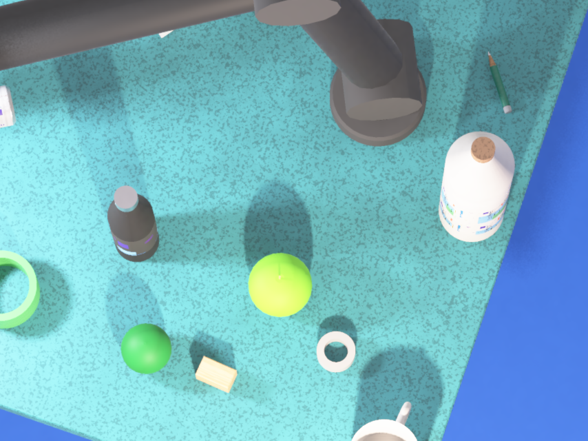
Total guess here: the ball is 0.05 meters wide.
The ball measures 0.07 meters across.
